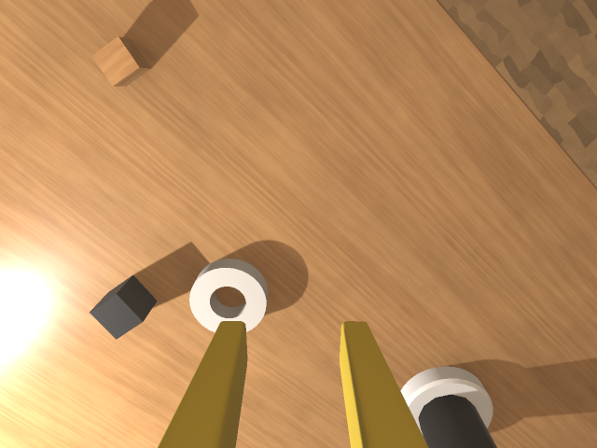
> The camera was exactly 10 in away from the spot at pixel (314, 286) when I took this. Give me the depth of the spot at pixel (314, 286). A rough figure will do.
10 in
